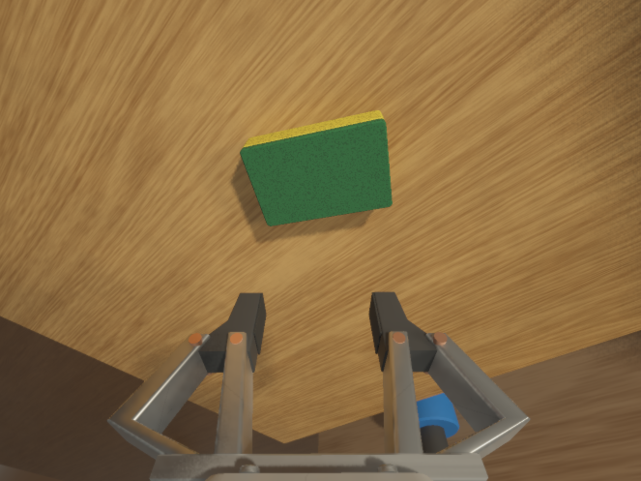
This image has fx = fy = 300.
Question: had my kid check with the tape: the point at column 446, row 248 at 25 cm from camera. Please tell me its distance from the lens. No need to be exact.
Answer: 25 cm.

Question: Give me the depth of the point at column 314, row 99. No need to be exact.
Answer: About 18 cm.

